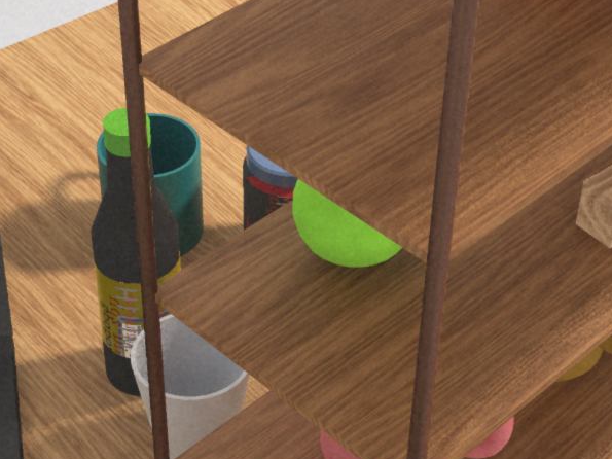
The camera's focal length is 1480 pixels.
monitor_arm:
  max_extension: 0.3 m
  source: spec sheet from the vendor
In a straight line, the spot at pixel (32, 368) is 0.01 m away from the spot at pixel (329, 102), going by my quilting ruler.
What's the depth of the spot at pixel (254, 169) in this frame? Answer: 1.124 m.
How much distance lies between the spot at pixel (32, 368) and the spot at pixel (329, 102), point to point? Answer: Roughly 0.536 m. The 0.01 m figure must have the wrong number or unit.
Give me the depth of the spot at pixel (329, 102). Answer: 0.639 m.
